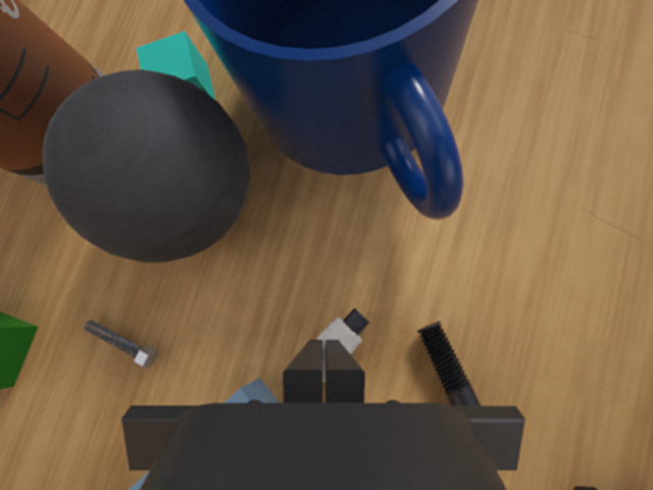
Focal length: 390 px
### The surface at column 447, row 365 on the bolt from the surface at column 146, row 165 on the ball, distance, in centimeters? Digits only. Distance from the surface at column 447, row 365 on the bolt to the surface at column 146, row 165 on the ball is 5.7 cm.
5.7

